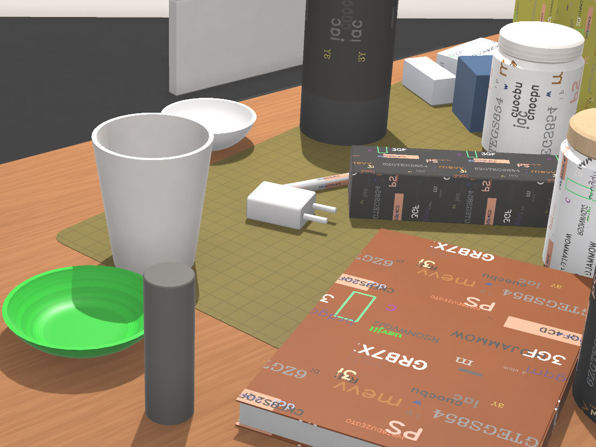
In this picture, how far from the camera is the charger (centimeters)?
82.6 cm.
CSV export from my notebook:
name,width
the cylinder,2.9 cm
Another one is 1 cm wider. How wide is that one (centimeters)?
3.9 cm.
